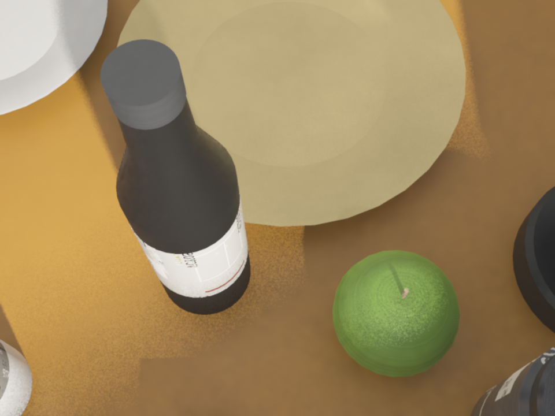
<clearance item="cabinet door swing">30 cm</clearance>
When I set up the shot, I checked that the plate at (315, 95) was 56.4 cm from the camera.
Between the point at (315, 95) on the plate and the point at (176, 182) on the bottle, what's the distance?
25.5 cm.
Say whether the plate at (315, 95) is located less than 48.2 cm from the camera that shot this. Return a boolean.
False
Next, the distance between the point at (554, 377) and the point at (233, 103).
32.4 cm.
